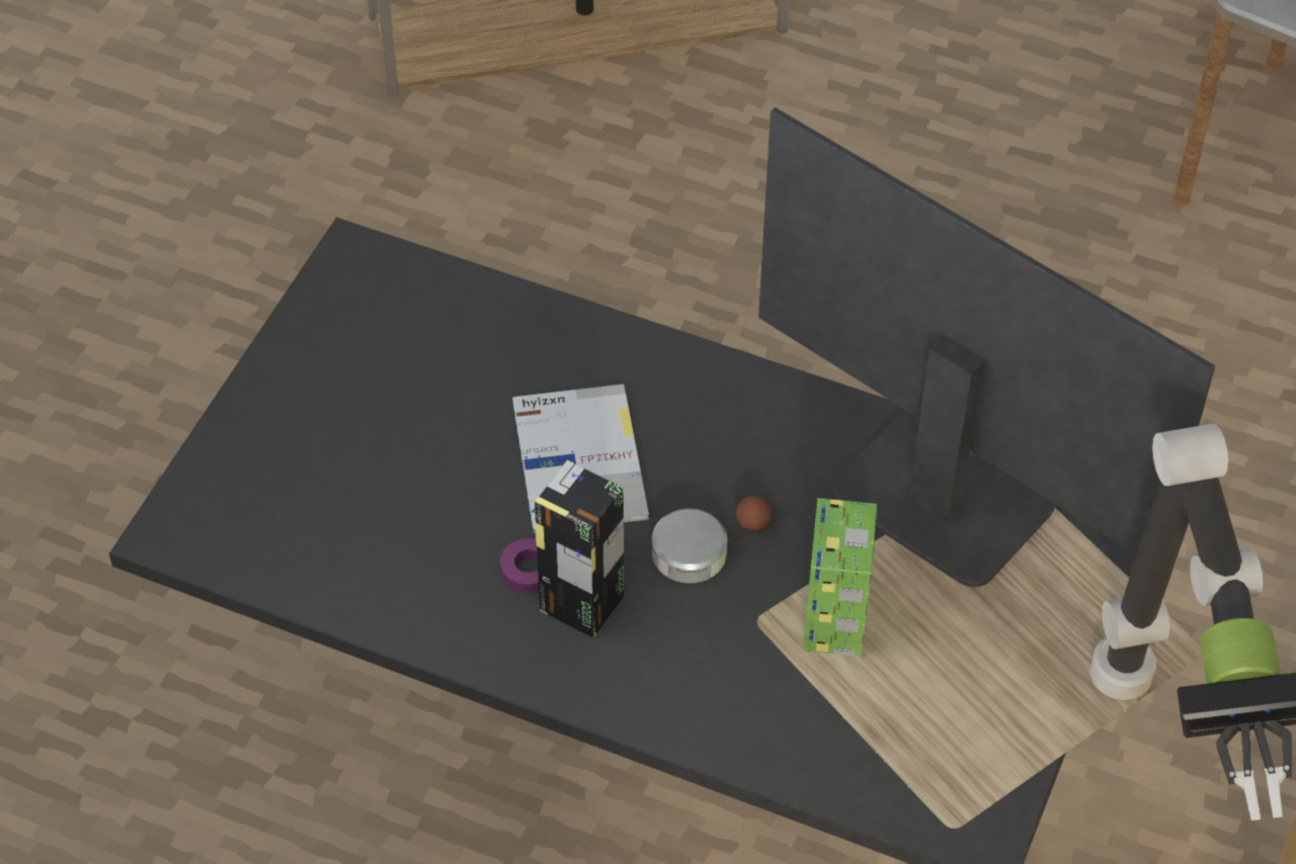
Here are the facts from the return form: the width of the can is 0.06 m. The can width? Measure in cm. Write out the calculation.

Physical size ≈ 6.0 cm (as stated)
Answer: 6.0 cm
